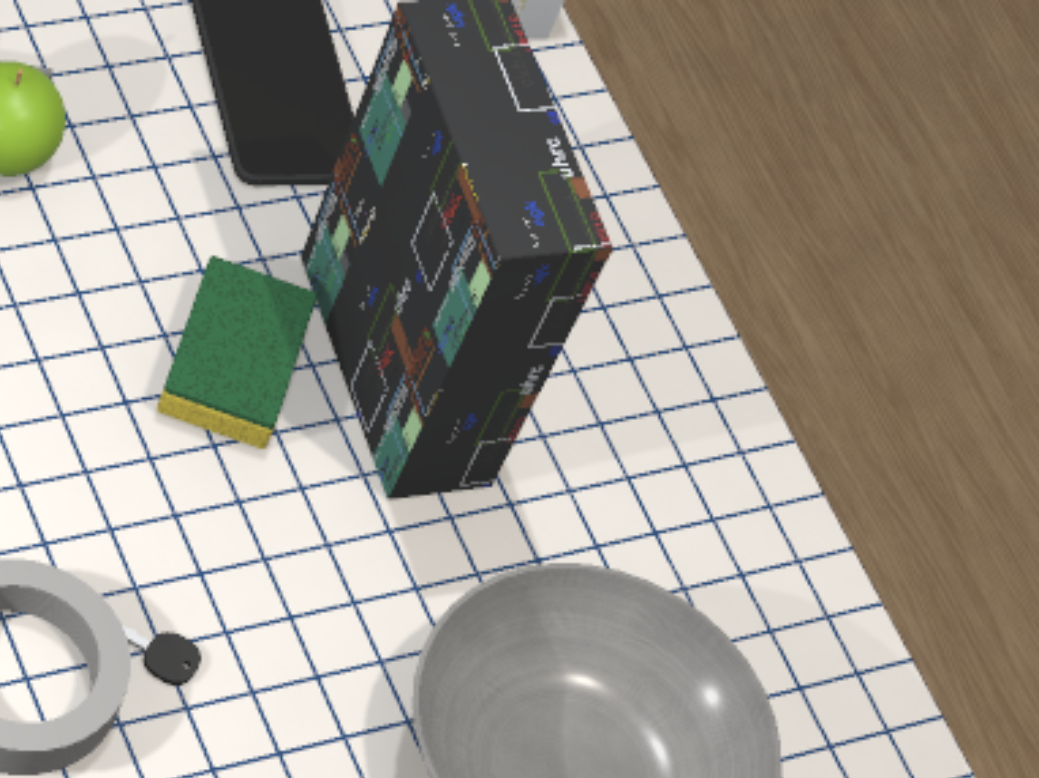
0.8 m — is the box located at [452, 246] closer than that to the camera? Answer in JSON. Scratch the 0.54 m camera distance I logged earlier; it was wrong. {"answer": false}
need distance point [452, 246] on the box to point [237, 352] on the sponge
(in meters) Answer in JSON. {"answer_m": 0.16}
